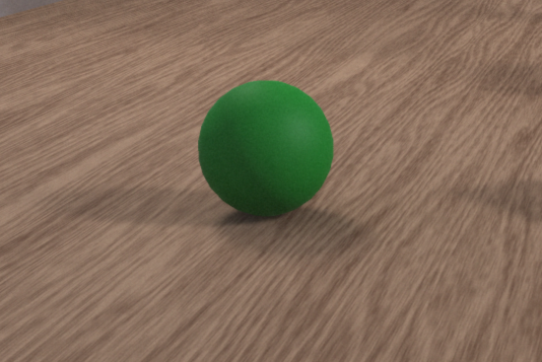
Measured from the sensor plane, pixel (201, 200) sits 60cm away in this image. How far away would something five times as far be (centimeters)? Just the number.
300

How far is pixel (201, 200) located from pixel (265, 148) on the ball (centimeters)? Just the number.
6.8

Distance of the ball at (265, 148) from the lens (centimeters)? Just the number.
54.2

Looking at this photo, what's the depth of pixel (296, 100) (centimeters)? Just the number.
55.3

